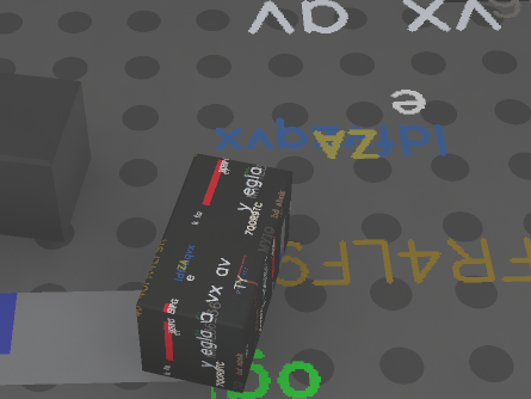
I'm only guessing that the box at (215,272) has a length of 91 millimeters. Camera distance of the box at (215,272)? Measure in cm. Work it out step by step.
True span ≈ 7.8 cm
Edge pixels: (180, 379), (244, 163)
Apparent span = √((244 - 180)² + (379 - 163)²) = 225 px
Focal length ≈ 1140 px
Depth = focal length × true span / apparent span = 1140 × 7.8 / 225 = 39.5 cm
